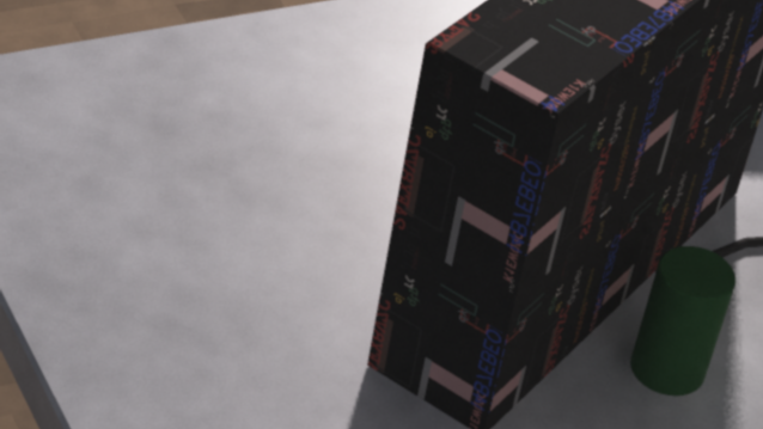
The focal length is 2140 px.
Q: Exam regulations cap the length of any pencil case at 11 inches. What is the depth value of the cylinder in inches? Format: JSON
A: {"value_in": 34.9}
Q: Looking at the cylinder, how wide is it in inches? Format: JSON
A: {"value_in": 1.3}
